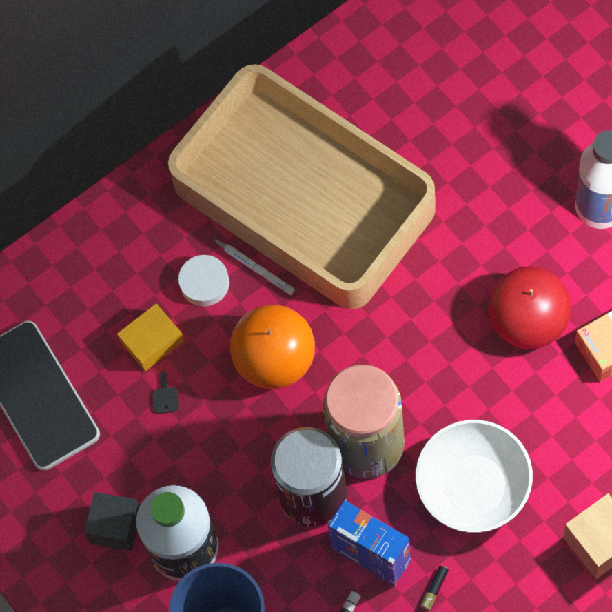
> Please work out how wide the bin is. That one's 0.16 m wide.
0.16 m, as you mentioned.
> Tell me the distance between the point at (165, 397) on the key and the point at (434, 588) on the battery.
0.33 m
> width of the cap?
0.05 m
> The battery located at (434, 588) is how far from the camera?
The camera is 2.36 m from the battery located at (434, 588).
